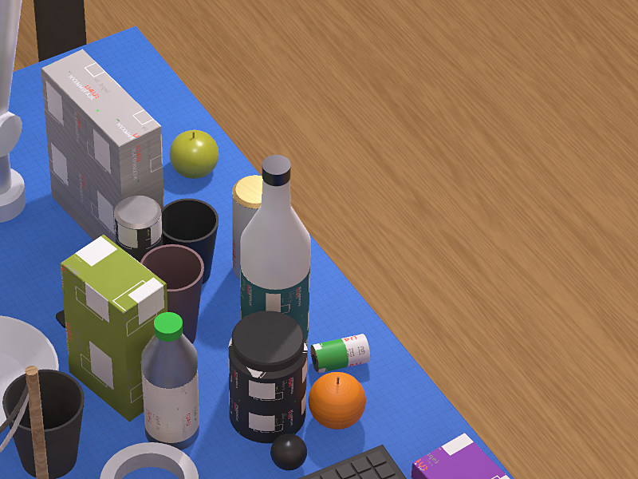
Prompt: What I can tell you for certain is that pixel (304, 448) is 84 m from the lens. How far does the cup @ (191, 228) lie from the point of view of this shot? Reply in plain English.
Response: Roughly 2.77 m.

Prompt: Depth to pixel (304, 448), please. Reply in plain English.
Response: 84 m can't be right. It looks like about 2.56 m.

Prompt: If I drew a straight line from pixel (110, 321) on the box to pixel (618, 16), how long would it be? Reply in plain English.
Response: About 2.13 m.

